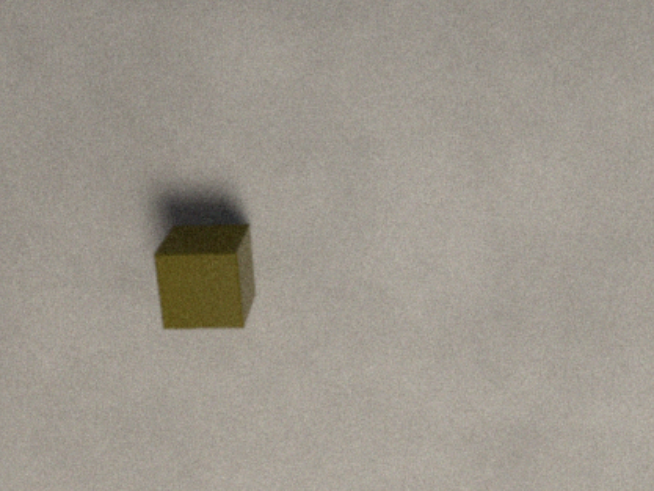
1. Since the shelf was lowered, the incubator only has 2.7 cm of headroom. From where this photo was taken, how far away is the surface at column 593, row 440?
32.7 cm.
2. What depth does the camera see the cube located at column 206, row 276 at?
27.7 cm.
